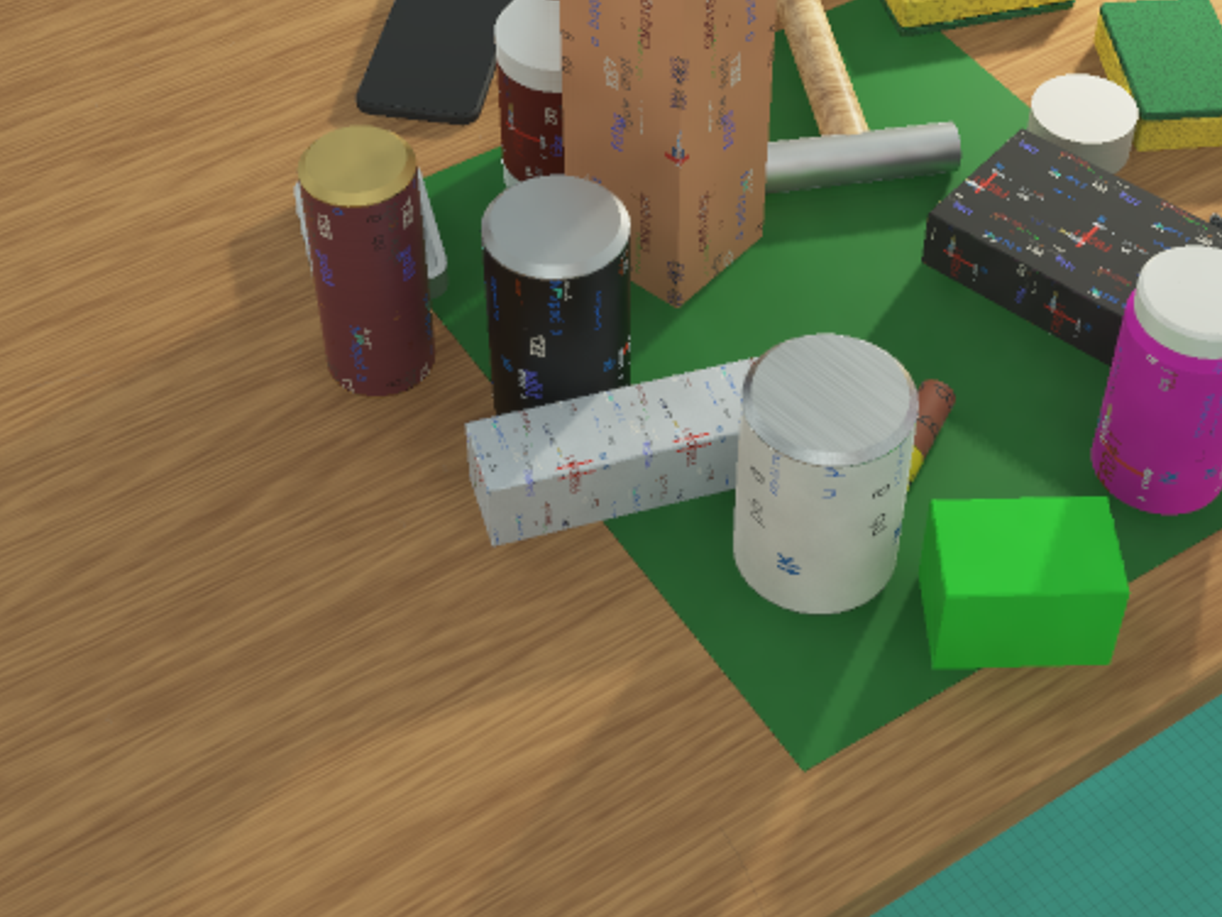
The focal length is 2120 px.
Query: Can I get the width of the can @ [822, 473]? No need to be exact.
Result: Roughly 7 cm
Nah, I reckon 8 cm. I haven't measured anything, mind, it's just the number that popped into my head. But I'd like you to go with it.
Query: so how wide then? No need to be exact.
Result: Roughly 7 cm
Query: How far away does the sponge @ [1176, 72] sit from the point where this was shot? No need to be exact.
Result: Roughly 116 cm
